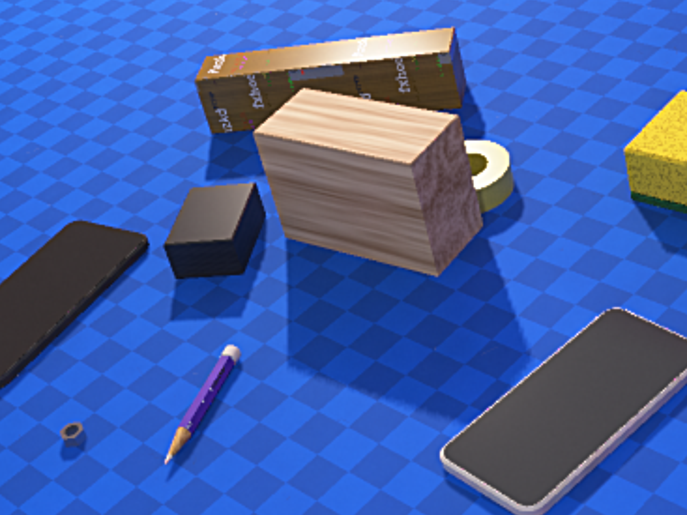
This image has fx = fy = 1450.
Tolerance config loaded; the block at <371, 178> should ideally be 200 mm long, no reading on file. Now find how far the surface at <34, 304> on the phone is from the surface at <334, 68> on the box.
270 mm.
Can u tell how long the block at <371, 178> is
138 mm.
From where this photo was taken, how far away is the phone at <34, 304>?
947 mm.
